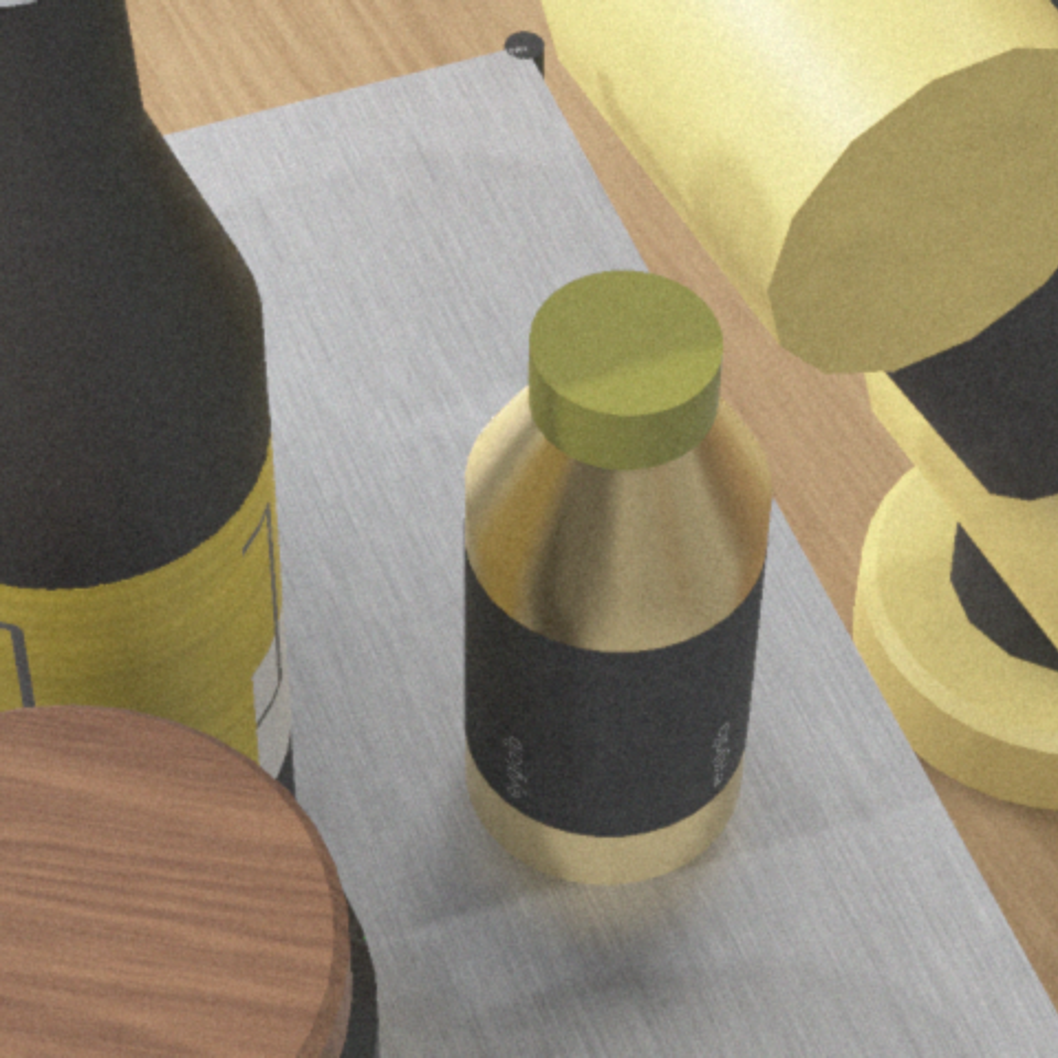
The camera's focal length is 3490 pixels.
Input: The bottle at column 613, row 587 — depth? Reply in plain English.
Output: Estimated at 0.55 m.
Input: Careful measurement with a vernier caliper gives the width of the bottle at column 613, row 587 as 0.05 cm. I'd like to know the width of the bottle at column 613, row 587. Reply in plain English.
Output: Roughly 0.05 m. The 0.05 cm figure must have the wrong number or unit.
